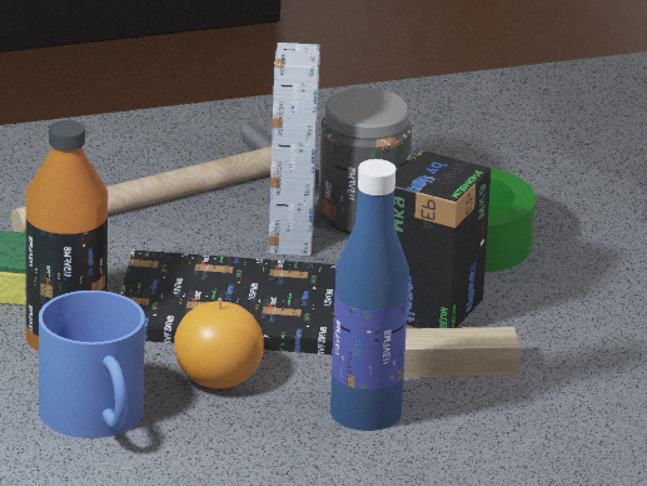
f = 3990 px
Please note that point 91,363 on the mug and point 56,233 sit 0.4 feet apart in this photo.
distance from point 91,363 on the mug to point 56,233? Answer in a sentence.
I'll go with the given 0.4 feet.

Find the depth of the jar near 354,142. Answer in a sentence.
It's 10 feet away.

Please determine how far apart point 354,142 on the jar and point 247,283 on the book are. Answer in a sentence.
I get 0.5 feet.

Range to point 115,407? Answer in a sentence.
The depth is 9.1 feet.

